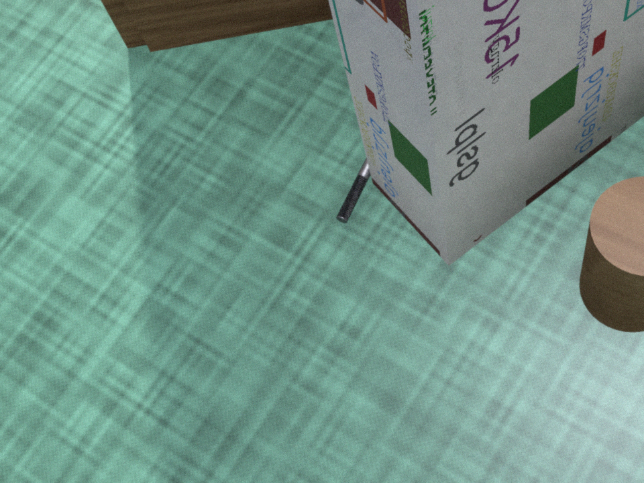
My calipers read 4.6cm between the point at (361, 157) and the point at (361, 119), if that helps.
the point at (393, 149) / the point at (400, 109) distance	3cm
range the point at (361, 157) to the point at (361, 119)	4.6cm
